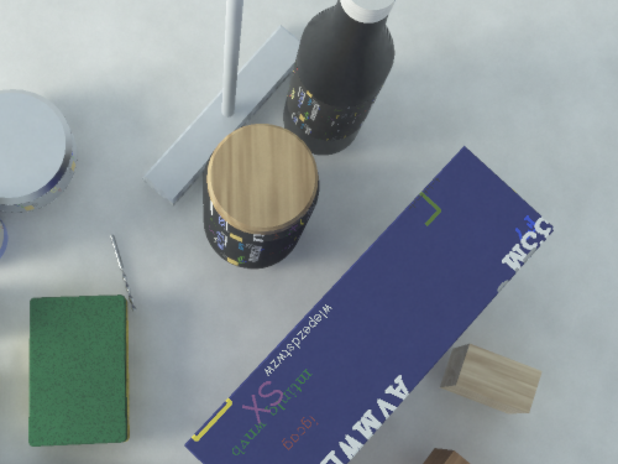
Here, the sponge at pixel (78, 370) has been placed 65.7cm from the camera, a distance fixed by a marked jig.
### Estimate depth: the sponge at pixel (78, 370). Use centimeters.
65.7cm.

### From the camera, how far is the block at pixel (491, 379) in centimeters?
66.2cm.

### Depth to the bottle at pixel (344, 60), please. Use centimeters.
56.9cm.

